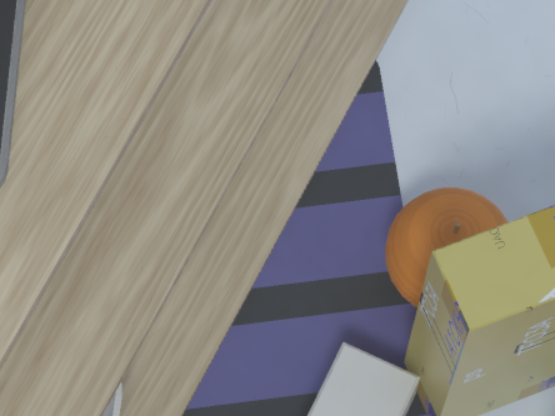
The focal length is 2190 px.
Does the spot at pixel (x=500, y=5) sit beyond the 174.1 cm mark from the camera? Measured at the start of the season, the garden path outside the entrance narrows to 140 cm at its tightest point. Nope.
